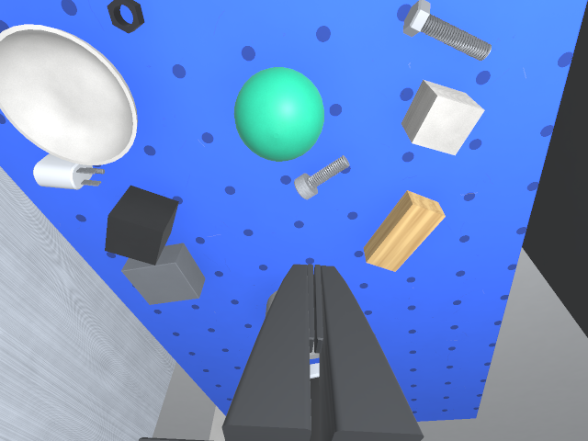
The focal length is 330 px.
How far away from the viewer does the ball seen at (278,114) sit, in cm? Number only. 21.4
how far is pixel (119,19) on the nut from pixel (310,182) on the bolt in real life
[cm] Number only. 18.8
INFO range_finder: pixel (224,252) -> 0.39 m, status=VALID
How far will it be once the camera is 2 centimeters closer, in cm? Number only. 37
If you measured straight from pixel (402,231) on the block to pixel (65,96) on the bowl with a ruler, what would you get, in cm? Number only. 32.4
